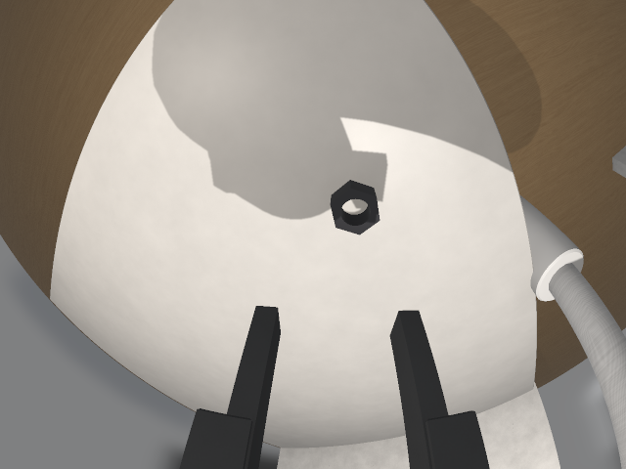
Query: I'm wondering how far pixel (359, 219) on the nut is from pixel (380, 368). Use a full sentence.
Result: A straight line from pixel (359, 219) on the nut to pixel (380, 368) would be 28.7 cm long.
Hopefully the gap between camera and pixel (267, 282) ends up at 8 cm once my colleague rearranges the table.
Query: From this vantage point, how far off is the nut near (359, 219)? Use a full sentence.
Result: The depth of the nut near (359, 219) is 22.7 cm.
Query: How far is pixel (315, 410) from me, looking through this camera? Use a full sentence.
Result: Along the camera's viewing axis, pixel (315, 410) is 51 cm out.
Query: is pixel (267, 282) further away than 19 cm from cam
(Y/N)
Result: Y
